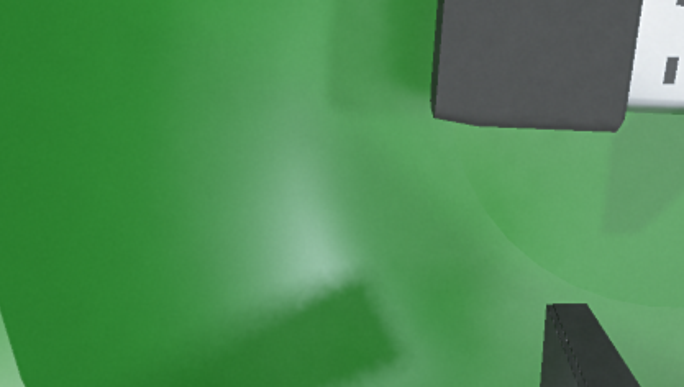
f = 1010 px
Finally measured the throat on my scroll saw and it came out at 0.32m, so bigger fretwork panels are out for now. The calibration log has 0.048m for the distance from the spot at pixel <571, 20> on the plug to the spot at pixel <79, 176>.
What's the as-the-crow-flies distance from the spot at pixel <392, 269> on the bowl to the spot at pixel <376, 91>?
0.02m
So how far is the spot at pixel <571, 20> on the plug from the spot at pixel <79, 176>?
0.048m
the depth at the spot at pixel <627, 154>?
0.112m
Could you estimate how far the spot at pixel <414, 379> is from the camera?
0.114m
